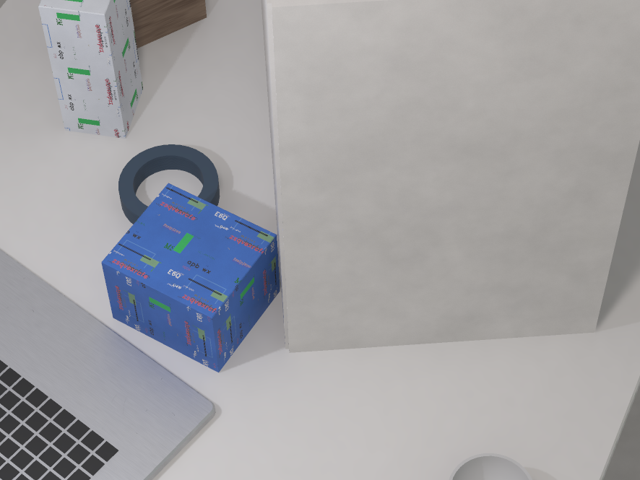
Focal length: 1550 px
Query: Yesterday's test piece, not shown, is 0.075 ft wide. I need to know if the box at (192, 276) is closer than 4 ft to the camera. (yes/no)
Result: No.
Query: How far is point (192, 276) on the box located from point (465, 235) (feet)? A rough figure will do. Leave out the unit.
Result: 1
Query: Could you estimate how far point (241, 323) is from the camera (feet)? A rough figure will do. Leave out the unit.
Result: 5
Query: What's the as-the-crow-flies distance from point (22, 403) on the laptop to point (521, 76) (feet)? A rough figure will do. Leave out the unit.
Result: 2
